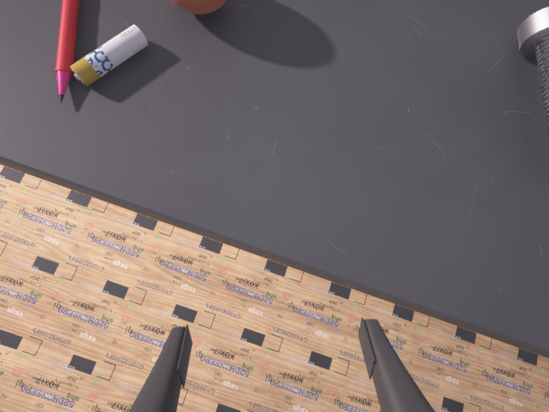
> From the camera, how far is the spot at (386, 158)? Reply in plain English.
Maybe 9.6 inches.
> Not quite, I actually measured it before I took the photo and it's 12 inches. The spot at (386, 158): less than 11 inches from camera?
No.
